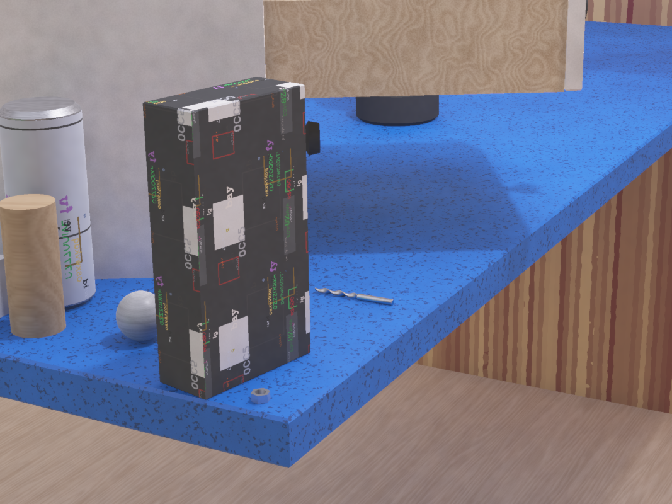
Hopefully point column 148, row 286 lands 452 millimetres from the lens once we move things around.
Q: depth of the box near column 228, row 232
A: About 730 millimetres
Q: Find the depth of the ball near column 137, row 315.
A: About 810 millimetres
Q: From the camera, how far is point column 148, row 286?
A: About 920 millimetres
